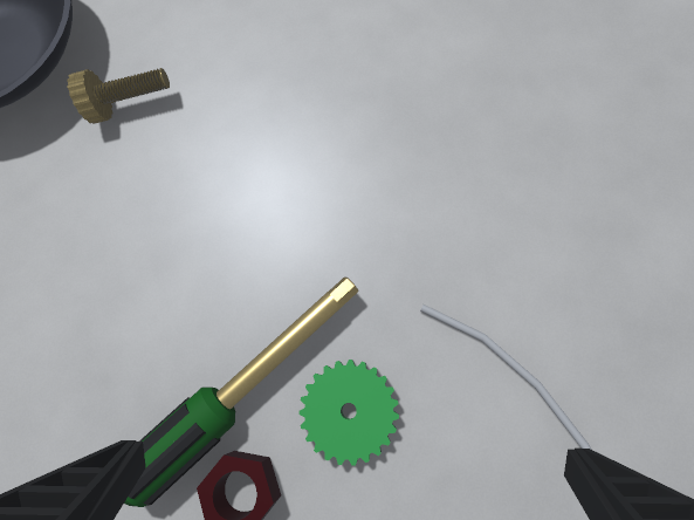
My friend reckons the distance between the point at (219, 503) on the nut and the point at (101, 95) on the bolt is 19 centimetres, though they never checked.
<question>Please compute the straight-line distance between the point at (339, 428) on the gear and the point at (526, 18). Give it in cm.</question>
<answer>~21.4 cm</answer>
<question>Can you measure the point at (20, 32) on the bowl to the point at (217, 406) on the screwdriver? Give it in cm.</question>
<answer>~23 cm</answer>
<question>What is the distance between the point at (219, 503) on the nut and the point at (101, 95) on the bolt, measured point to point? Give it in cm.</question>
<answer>~18.9 cm</answer>
